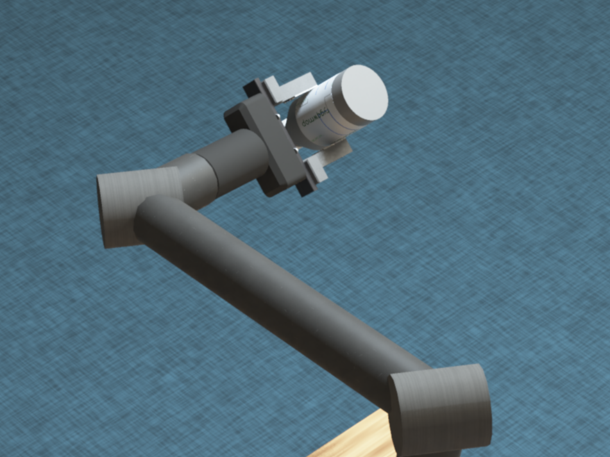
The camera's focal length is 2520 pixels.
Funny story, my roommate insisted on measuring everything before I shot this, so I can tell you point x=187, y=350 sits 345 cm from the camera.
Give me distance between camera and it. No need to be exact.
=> 345 cm
